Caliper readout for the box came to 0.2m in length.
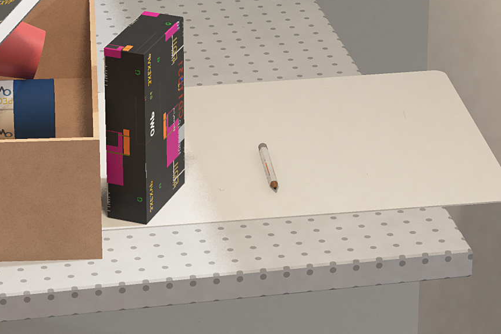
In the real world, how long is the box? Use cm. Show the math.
True size = 20.0 cm (from the question)
Answer: 20.0 cm
